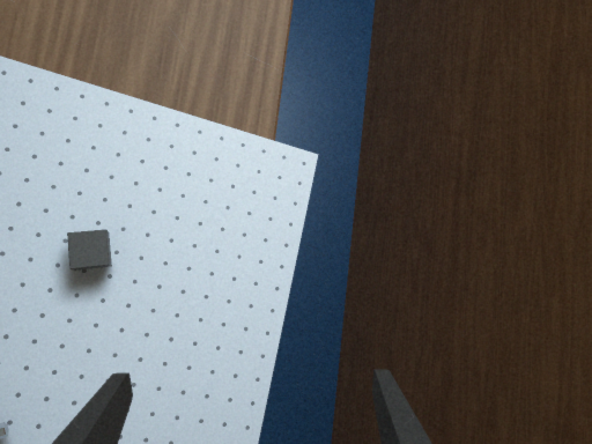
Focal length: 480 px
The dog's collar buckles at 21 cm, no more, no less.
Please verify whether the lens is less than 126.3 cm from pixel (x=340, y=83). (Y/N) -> Y
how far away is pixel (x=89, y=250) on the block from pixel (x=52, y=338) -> 5.8 cm
